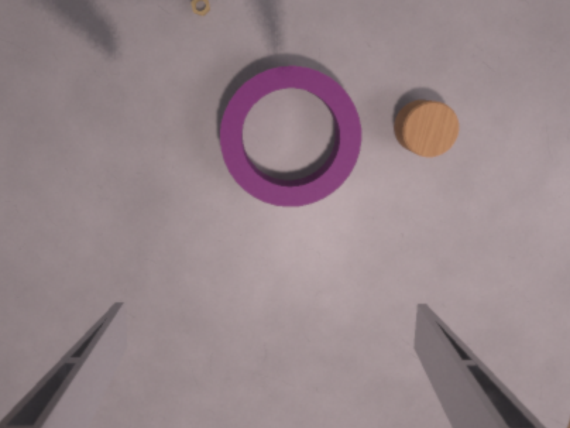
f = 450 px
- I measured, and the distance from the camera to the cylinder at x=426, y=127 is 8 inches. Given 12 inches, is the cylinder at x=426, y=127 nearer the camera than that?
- yep
